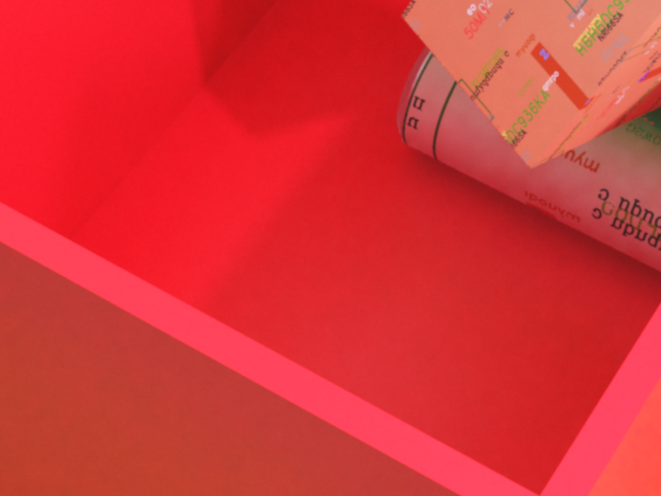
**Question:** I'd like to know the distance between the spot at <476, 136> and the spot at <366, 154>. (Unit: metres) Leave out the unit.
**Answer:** 0.06

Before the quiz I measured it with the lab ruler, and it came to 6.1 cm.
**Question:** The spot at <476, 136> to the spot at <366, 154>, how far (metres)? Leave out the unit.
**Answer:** 0.061

